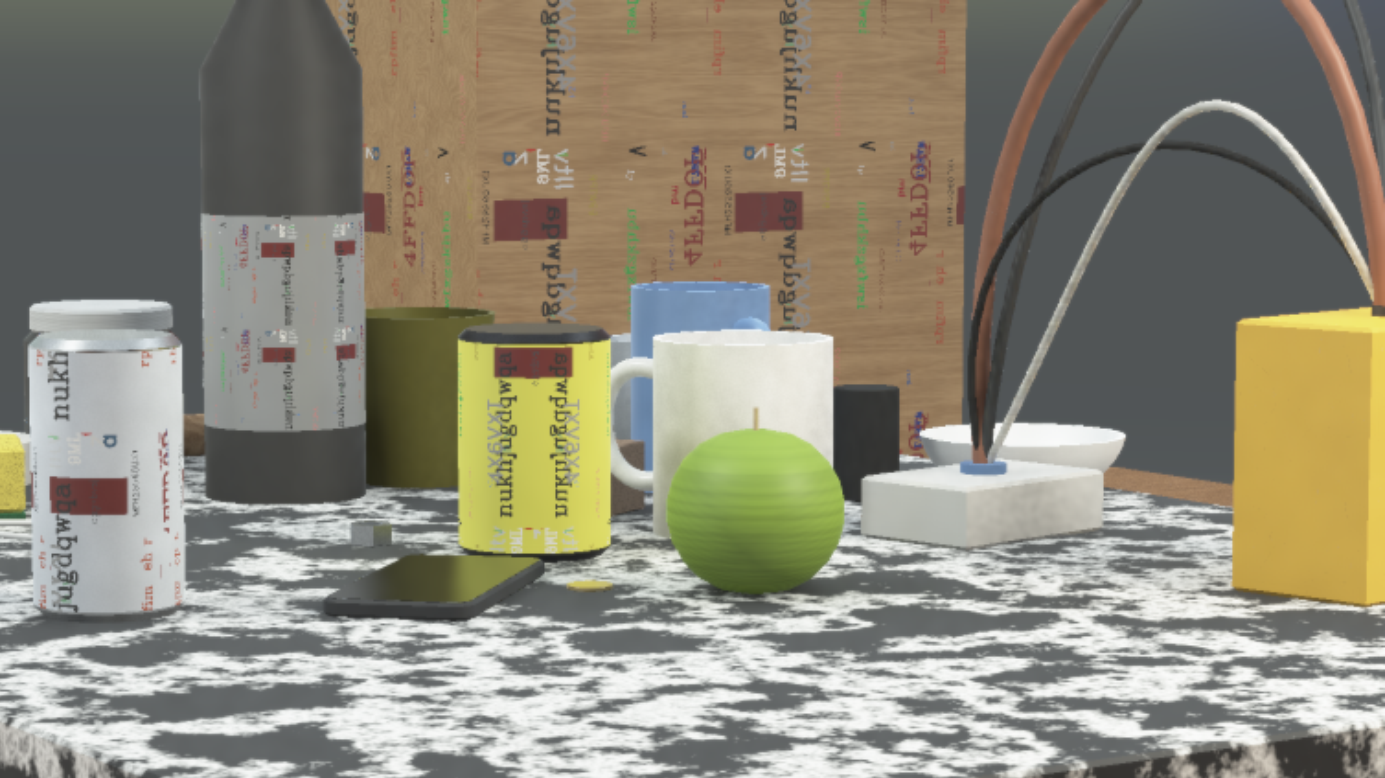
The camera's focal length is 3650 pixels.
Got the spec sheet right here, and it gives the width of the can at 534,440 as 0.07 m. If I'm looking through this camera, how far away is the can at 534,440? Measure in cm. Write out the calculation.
Real size = 7.0 cm (as stated)
Endpoints: (458, 443), (609, 443)
Size in the image = 609 − 458 = 151 px
Depth = focal length × real size / size in the image = 3650 × 7.0 / 151 = 169.2 cm
